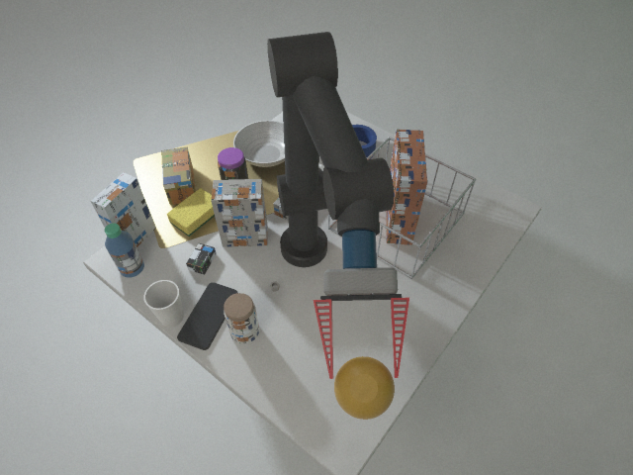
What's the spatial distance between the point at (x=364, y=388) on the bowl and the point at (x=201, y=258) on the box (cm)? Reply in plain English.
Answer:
In the real scene, the point at (x=364, y=388) on the bowl and the point at (x=201, y=258) on the box are separated by 56.3cm, point to point.
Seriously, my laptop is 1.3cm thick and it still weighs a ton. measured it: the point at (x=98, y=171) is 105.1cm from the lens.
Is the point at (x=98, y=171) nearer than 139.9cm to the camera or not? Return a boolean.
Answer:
true
